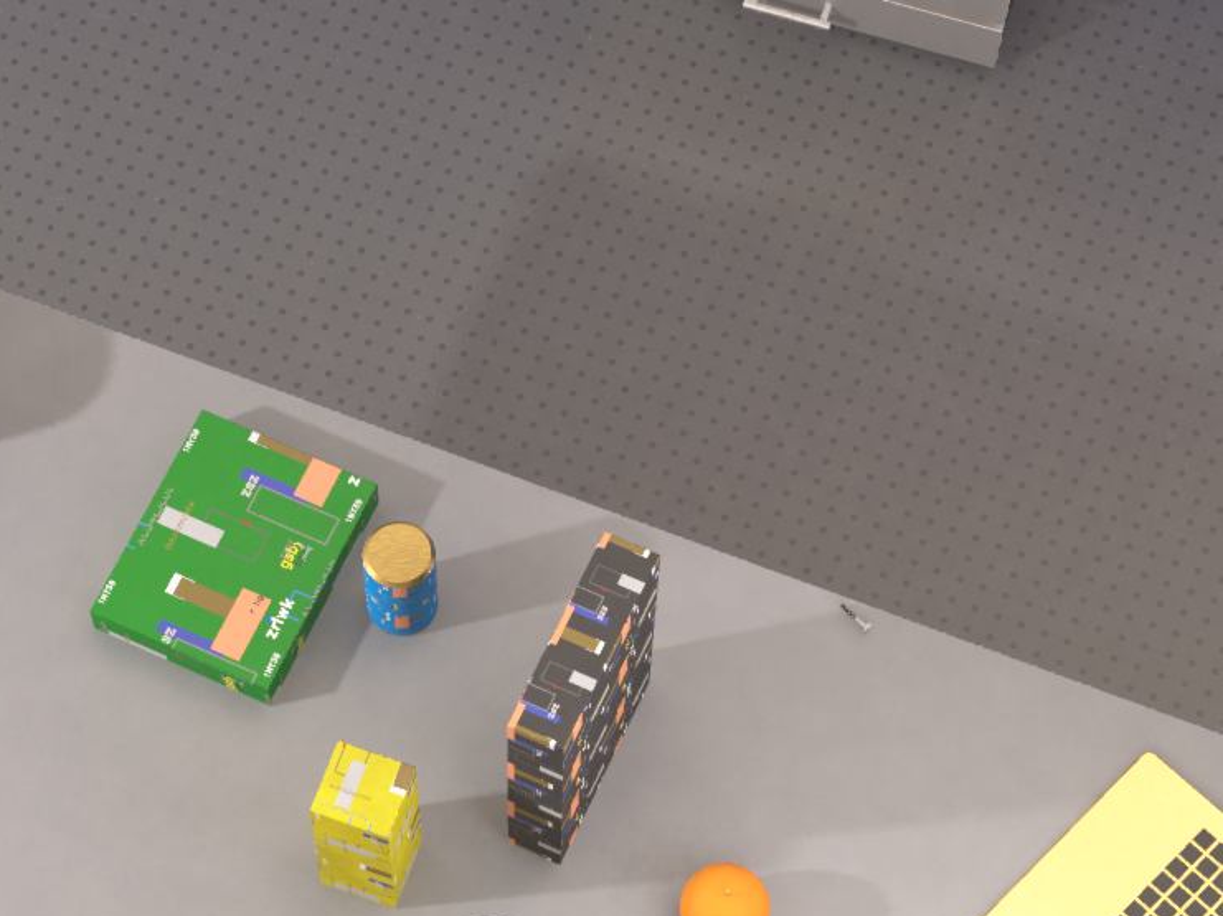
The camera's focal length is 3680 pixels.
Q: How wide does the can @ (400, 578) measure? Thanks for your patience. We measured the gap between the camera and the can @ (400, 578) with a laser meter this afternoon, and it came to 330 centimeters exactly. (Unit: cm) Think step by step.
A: Distance = 330.0 cm, as given
Endpoints: (366, 580), (436, 576)
Size in pixels = √((436 − 366)² + (580 − 576)²) = 70 px
Real size = distance × size in pixels ÷ focal length = 330.0 × 70 ÷ 3680 = 6.3 cm
